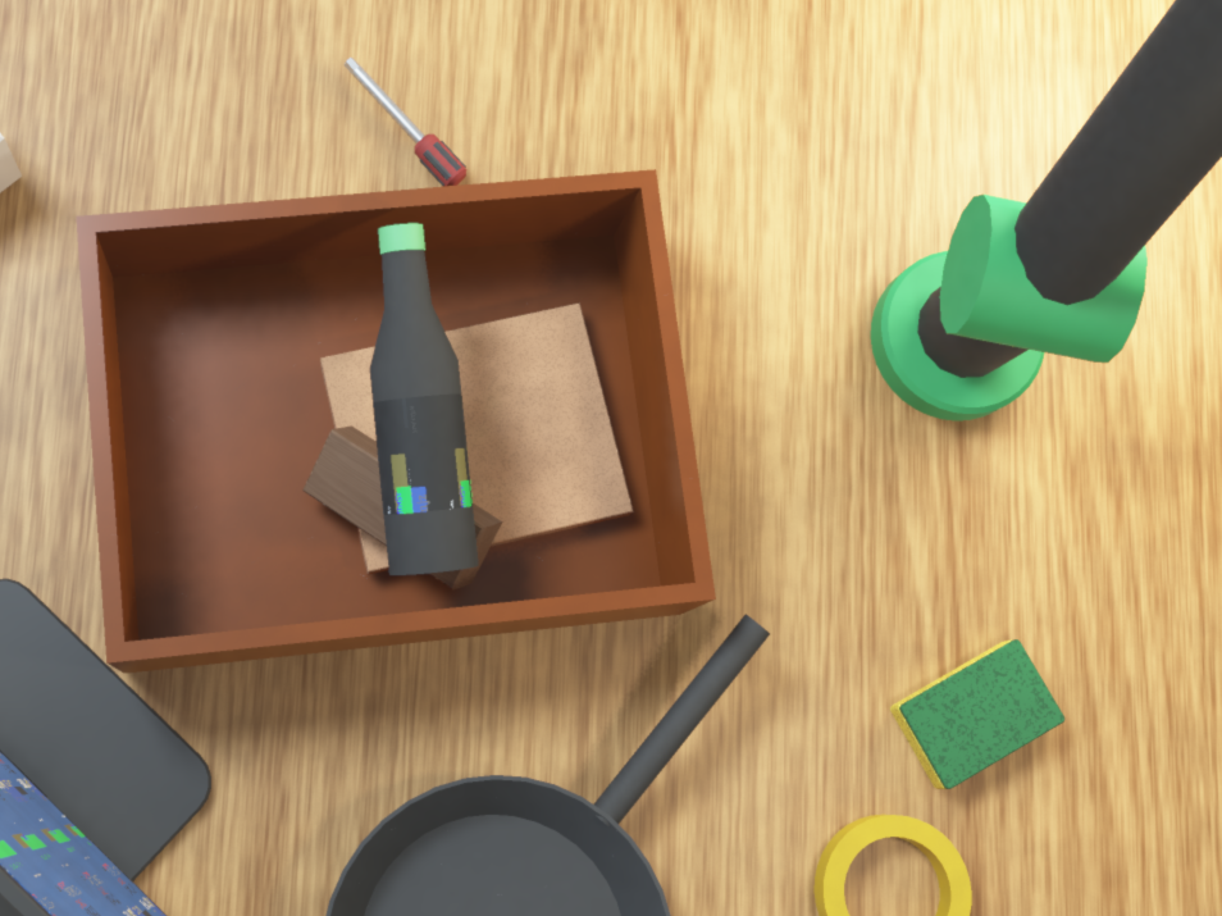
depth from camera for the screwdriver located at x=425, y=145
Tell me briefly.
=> 1.39 metres.
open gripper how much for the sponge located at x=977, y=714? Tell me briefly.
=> Something like 0.07 metres.
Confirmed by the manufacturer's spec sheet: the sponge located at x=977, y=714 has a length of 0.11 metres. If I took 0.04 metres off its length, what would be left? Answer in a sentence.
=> Going by the figure you gave, it's 0.07 metres.
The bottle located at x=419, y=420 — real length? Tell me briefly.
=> 0.24 metres.
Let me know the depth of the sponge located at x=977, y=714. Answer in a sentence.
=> The depth is 1.35 metres.
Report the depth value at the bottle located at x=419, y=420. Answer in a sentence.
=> That's 1.24 metres.
